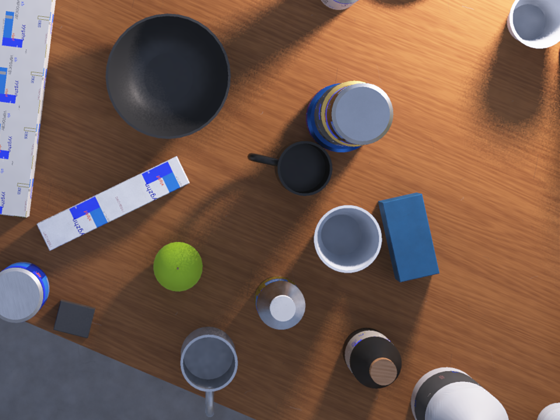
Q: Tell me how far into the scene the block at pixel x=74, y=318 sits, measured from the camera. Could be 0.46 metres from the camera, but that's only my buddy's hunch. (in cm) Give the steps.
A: Actual span ≈ 4.3 cm
Edges: (57, 314), (91, 323)
Span in pixels = √((91 - 57)² + (323 - 314)²) = 35 px
Focal length ≈ 2110 px
Depth = focal length × actual span / span in pixels = 2110 × 4.3 / 35 = 259.2 cm
